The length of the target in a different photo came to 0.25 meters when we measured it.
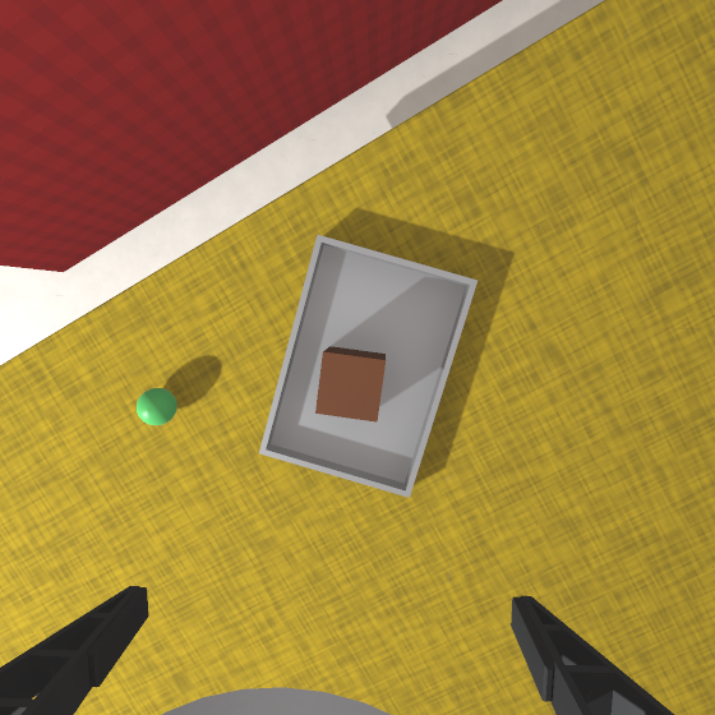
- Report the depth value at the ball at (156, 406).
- 0.409 meters.
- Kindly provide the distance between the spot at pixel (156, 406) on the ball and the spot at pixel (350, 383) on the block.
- 0.181 meters.
